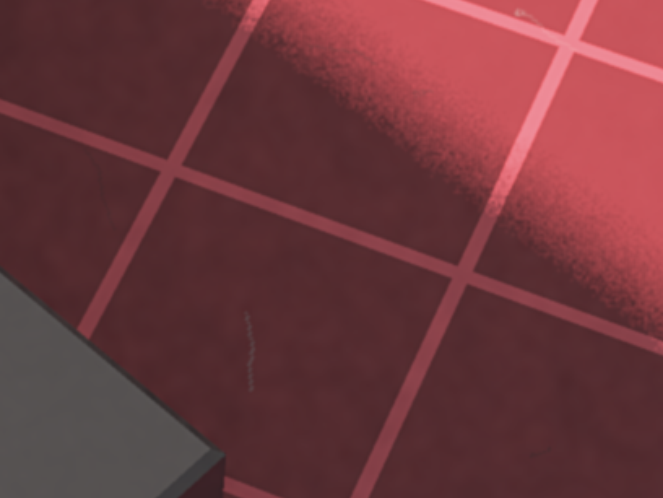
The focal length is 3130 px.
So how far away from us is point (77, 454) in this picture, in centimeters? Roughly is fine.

22 centimetres

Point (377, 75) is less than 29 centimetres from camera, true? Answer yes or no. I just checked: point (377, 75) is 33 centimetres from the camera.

No

